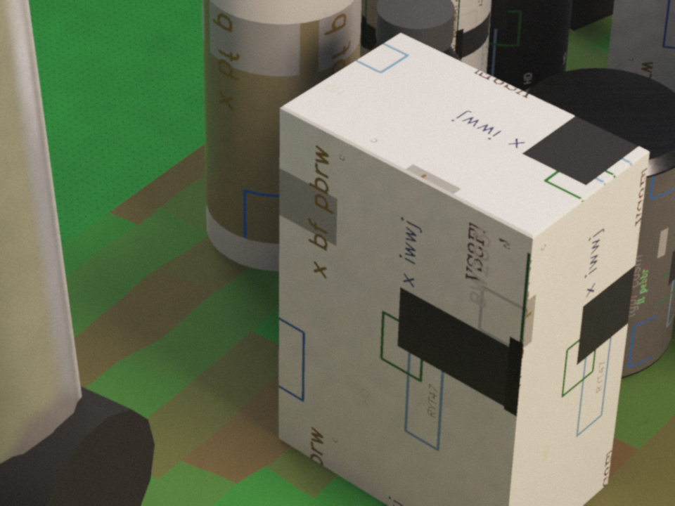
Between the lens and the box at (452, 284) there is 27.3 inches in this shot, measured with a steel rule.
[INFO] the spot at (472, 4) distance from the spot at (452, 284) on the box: 7.4 inches
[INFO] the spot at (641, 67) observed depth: 35.2 inches
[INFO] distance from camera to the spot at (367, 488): 30.4 inches
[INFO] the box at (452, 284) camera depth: 27.3 inches
